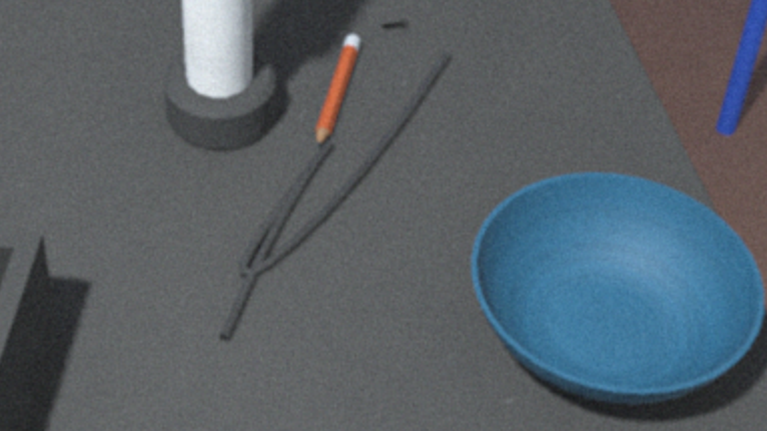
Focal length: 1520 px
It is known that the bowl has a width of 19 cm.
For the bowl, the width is 19 cm.
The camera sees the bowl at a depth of 109 cm.
